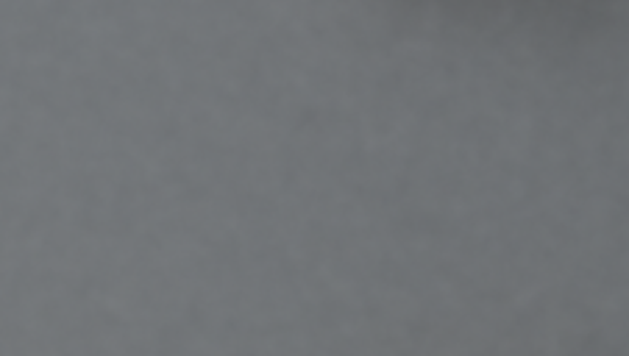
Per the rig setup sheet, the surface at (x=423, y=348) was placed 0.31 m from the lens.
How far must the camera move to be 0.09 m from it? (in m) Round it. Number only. 0.22
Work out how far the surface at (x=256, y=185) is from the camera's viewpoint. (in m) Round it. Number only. 0.28
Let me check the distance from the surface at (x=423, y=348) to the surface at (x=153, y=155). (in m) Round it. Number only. 0.12
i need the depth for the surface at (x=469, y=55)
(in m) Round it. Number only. 0.28
